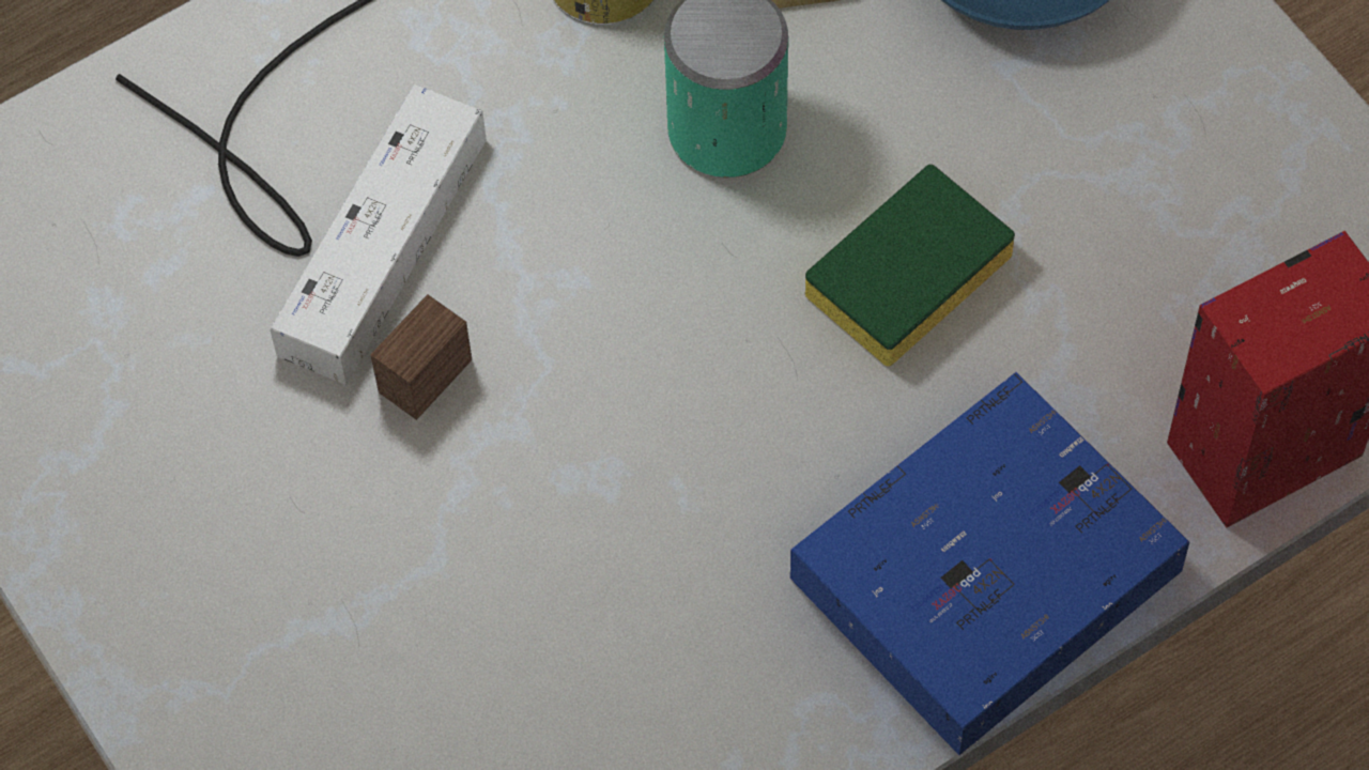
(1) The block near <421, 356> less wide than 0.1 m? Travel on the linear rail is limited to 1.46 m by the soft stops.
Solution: Yes
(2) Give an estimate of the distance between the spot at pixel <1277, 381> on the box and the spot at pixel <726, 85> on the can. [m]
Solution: Around 0.38 m, point to point.
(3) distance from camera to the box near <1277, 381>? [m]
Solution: Roughly 1.87 m from the viewpoint.
